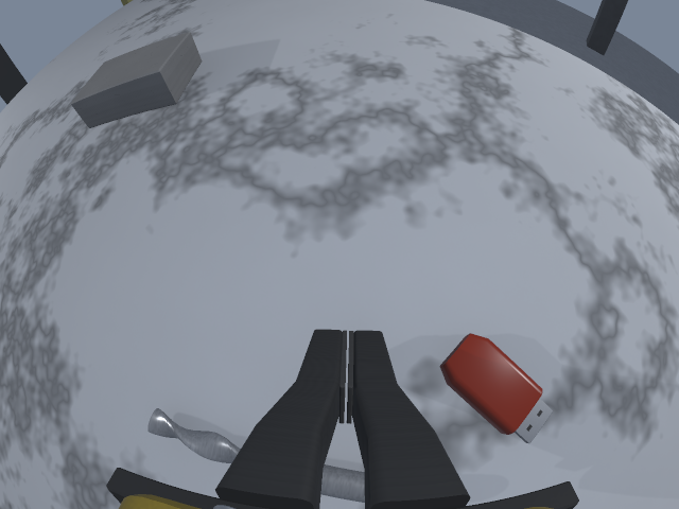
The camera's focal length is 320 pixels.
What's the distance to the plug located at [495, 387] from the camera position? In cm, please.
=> 8.5 cm
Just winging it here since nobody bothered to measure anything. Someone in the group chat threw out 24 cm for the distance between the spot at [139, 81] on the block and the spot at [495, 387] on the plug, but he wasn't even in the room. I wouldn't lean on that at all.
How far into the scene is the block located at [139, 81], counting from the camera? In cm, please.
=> 15.3 cm
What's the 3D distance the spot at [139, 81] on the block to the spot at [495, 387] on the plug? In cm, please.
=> 24.3 cm
